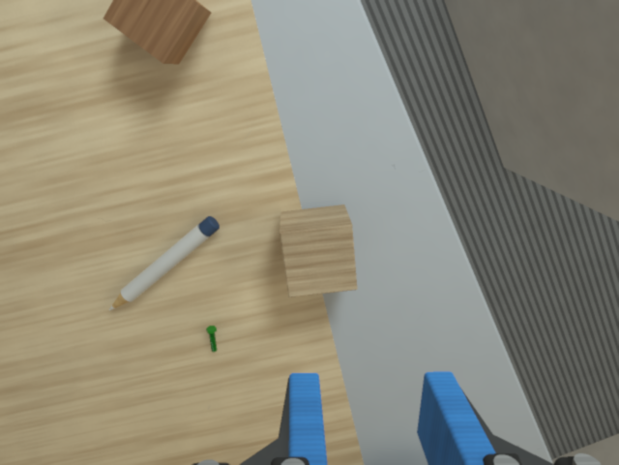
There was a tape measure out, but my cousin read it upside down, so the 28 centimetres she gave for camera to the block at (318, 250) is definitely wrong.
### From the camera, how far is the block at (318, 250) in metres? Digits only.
0.251

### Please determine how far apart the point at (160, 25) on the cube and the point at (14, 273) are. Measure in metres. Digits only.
0.188

